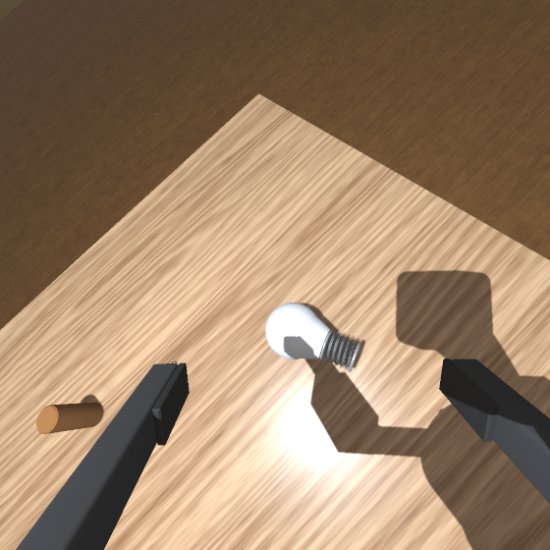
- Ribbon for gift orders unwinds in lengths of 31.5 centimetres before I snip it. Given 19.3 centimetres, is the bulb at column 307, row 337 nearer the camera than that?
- nope
